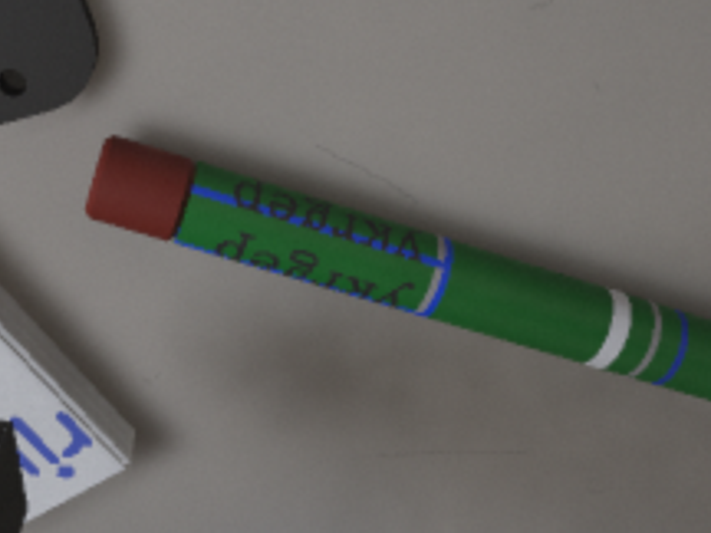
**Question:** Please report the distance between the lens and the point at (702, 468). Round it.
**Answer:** 19 centimeters

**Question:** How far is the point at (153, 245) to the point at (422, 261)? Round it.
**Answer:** 4 centimeters

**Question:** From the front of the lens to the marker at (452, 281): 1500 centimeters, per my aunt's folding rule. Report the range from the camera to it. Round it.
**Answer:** It looks closer to 16 centimeters, so I'd double-check that 1500 centimeters.

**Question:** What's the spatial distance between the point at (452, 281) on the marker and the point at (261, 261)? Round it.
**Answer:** 3 centimeters

